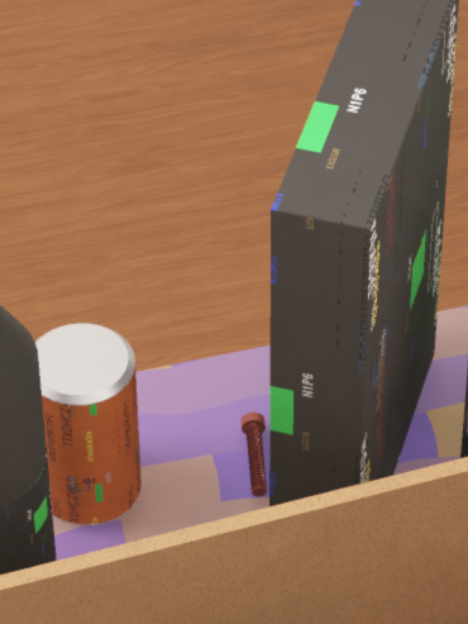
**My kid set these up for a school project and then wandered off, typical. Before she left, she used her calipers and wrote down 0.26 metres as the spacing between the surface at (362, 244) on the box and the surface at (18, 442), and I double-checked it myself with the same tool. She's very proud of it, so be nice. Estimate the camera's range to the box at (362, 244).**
1.79 metres.

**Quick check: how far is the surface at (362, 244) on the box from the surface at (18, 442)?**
0.26 metres.

